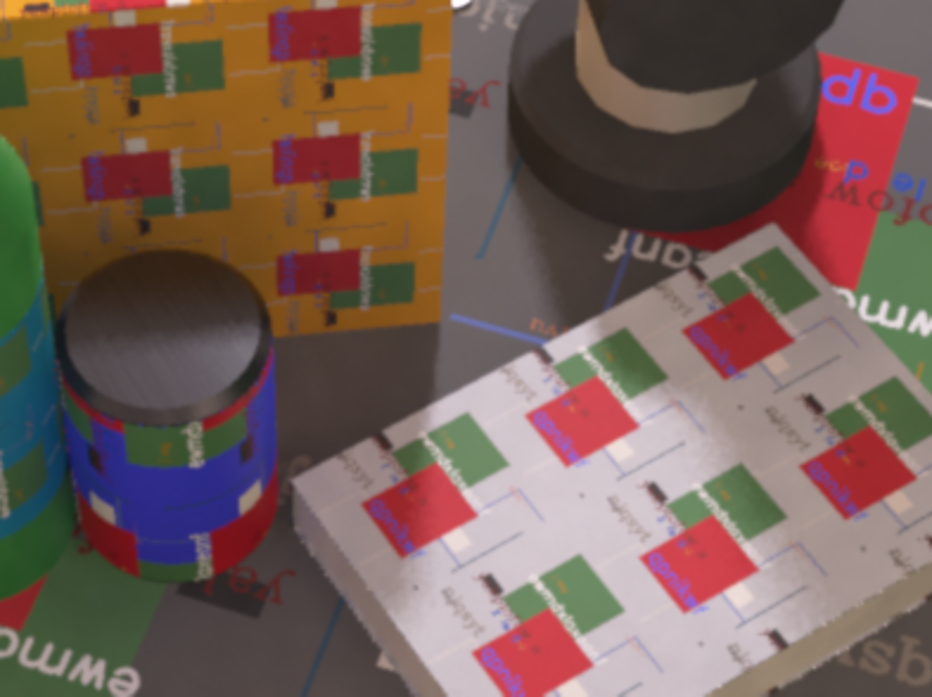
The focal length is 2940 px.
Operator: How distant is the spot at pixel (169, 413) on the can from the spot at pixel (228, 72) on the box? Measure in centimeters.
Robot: 11.9 centimeters.
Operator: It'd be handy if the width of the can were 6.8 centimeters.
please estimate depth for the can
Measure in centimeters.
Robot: 97.3 centimeters.
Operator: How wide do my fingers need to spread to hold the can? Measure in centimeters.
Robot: 7.2 centimeters.
